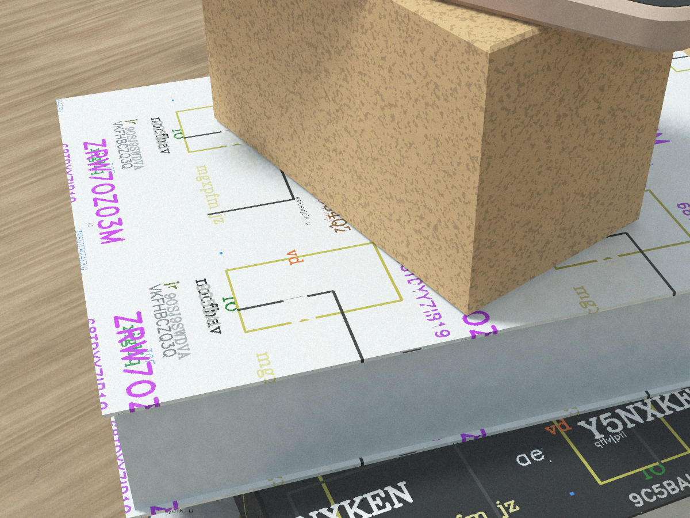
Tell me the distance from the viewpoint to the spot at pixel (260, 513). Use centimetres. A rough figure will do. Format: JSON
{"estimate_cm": 22}
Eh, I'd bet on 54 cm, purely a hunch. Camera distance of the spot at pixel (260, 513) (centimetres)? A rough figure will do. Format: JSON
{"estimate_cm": 22}
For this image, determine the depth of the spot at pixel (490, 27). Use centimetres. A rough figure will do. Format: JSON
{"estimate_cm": 18}
